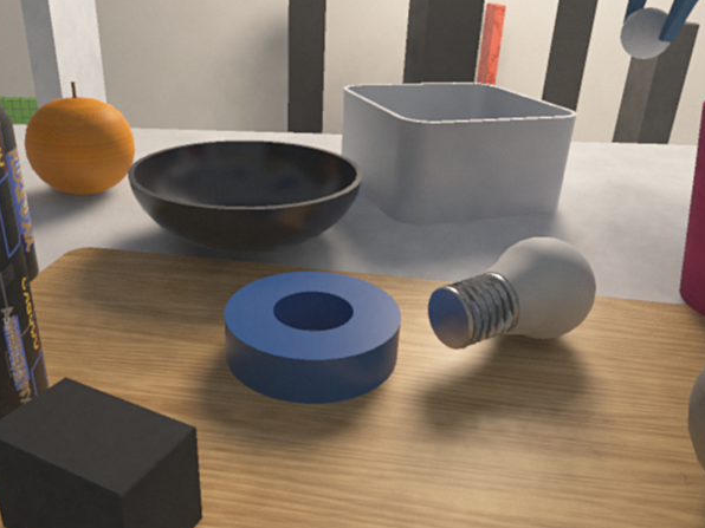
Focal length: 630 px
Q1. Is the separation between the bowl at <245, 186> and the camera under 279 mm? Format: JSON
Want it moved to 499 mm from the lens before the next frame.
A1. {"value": false}

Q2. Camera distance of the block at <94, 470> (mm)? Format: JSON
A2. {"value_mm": 148}

